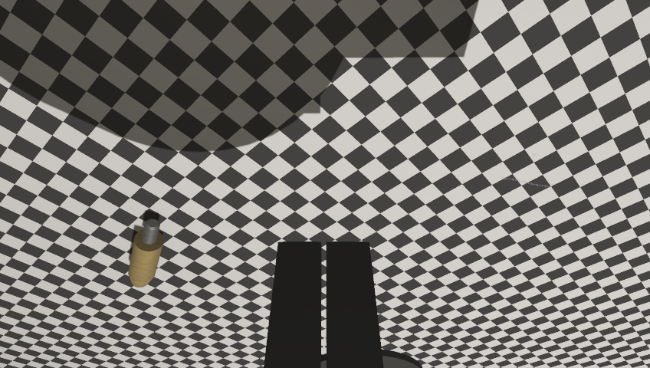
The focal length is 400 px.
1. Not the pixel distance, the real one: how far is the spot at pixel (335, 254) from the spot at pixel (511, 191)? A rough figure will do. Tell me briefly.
Looks like 4 inches.
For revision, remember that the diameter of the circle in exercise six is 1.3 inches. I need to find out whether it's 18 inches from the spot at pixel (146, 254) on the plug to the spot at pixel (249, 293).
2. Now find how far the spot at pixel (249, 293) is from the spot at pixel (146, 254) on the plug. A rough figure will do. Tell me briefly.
roughly 2 inches
